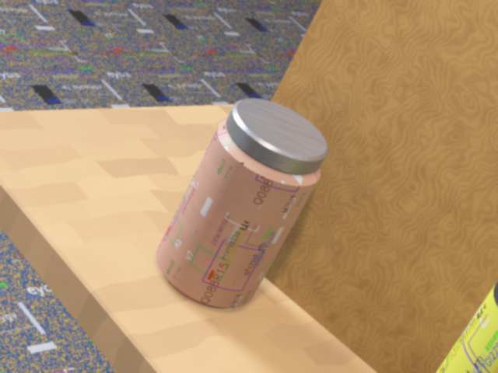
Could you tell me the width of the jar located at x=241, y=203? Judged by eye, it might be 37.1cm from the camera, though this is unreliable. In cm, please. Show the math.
Distance ≈ 84.1 cm
Edges: (192, 180), (290, 229)
Span in pixels = sqrt((290 - 192)^2 + (229 - 180)^2) = 110 px
Focal length ≈ 1250 px
Physical span = distance * span in pixels / focal length = 84.1 * 110 / 1250 = 7.4 cm
